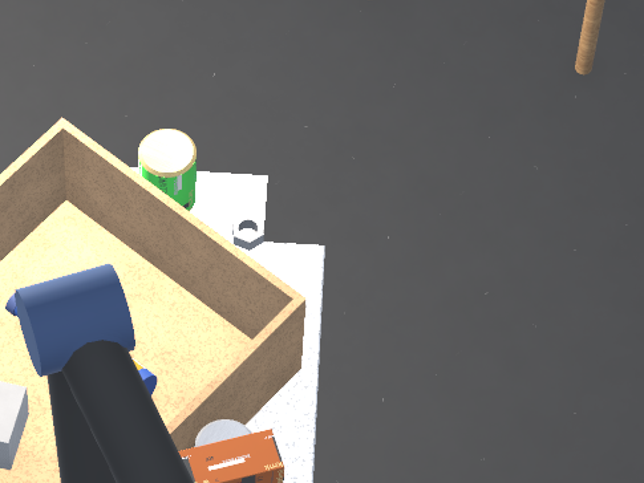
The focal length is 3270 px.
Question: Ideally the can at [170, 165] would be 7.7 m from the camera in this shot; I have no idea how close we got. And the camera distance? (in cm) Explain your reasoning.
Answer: Actual size: about 7.2 cm
Endpoints: (138, 169), (195, 169)
Size in pixels = 195 - 138 = 57 px
Distance = focal length * actual size / size in pixels = 3270 * 7.2 / 57 = 413.1 cm
